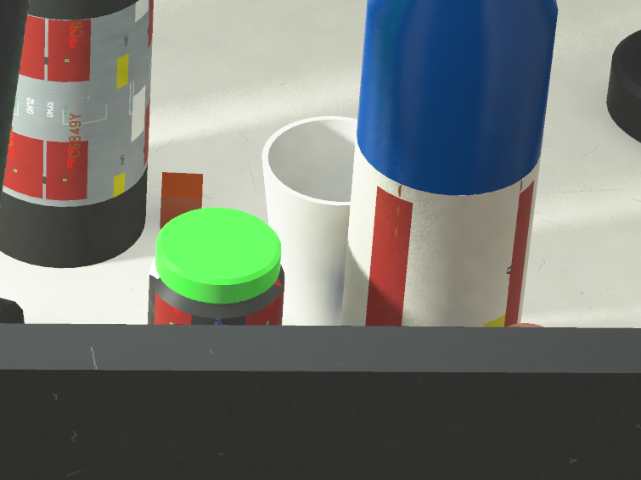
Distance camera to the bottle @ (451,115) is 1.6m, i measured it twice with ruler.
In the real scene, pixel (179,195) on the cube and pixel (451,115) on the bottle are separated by 0.27m, point to point.
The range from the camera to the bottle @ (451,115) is 1.6m.
